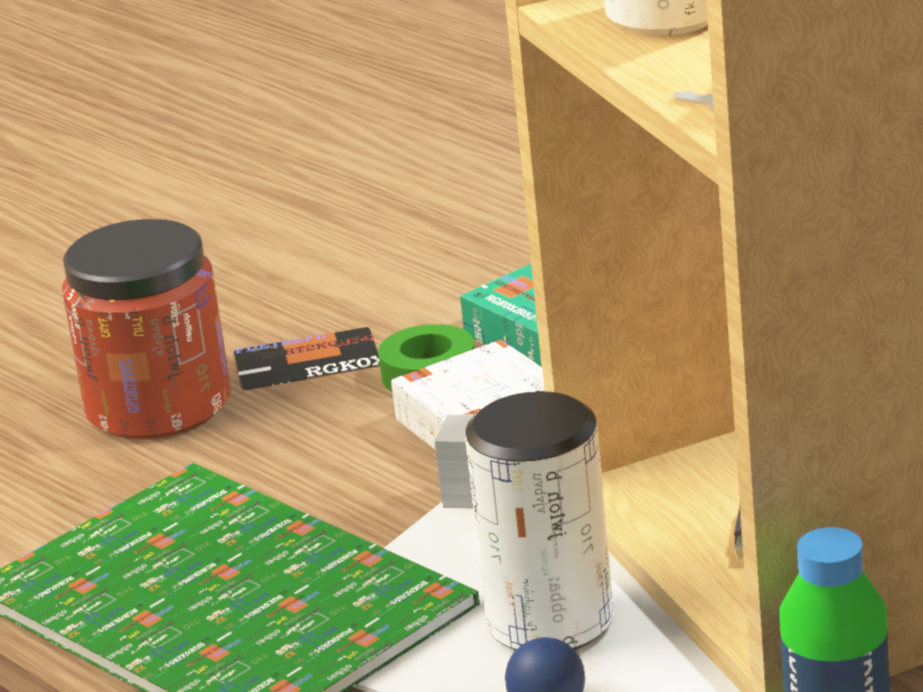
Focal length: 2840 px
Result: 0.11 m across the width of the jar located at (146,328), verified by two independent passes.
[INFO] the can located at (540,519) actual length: 0.16 m
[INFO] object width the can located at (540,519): 0.08 m
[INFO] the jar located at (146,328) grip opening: 0.11 m
